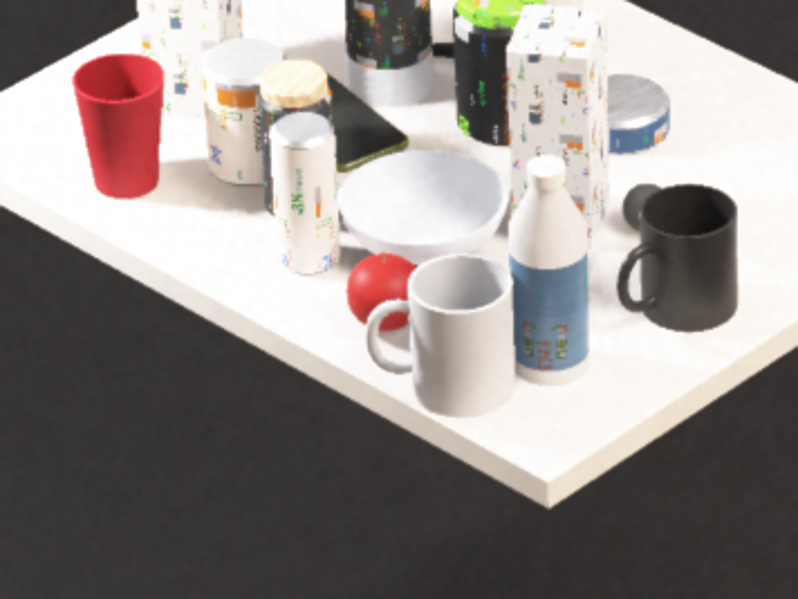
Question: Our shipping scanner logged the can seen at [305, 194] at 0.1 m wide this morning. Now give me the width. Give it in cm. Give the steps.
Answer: True size ≈ 10.0 cm, as given
No estimate is needed, so the answer is 10.0 cm.
